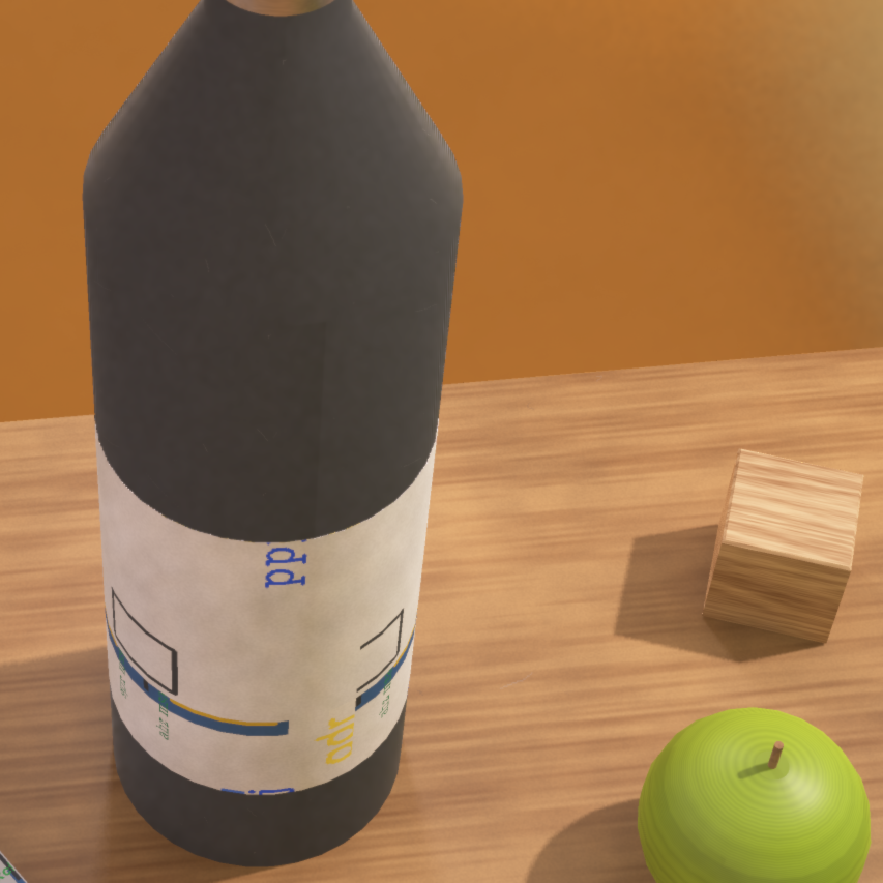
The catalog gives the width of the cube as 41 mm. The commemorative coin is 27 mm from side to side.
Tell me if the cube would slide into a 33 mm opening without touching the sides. No
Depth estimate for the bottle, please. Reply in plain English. Depth: 540 mm.
